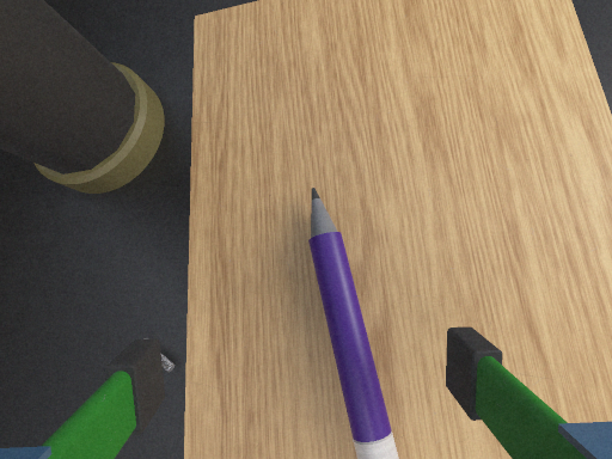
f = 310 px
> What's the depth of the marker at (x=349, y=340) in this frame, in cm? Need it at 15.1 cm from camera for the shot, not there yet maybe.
14.3 cm.
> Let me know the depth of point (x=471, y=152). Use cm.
16.9 cm.
